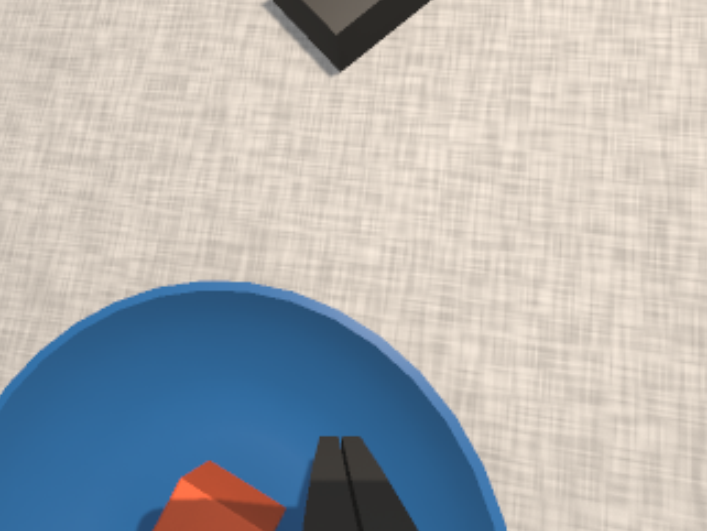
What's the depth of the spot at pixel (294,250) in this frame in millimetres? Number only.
195
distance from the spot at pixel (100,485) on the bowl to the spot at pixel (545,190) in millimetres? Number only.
183
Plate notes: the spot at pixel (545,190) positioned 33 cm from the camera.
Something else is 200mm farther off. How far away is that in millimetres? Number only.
530
